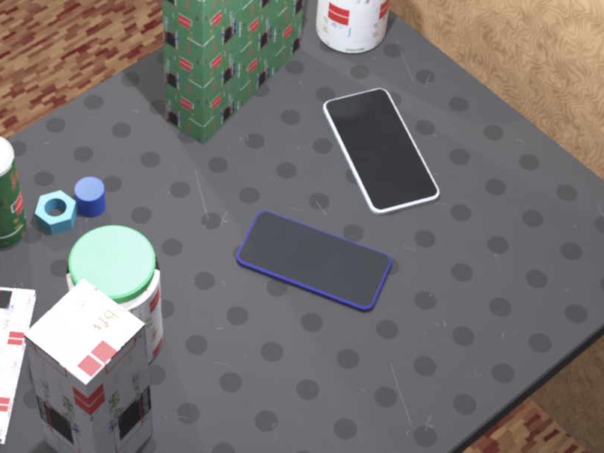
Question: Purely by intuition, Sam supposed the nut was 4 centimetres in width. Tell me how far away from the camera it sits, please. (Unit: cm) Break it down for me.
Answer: True span: about 4.3 cm
Endpoints: (36, 218), (75, 207)
Span in the image = sqrt((75 - 36)^2 + (218 - 207)^2) = 41 px
Focal length: about 1360 px
Depth = focal length * true span / span in the image = 1360 * 4.3 / 41 = 142.6 cm
